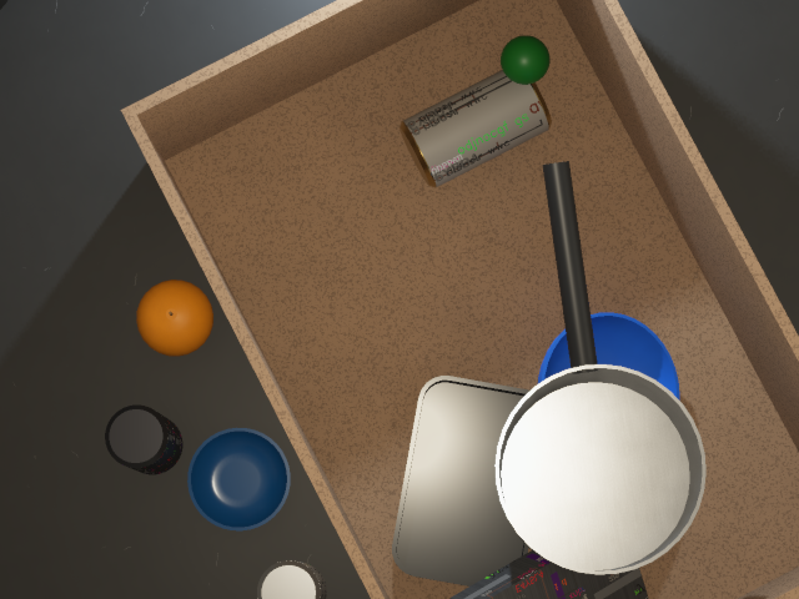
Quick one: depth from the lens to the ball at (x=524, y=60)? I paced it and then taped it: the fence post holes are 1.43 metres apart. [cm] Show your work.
Real size ≈ 4.2 cm
Edge pixels: (507, 77), (542, 42)
Apparent size = √((542 − 507)² + (77 − 42)²) = 49 px
Focal length ≈ 2470 px
Depth = focal length × real size / apparent size = 2470 × 4.2 / 49 = 211.7 cm
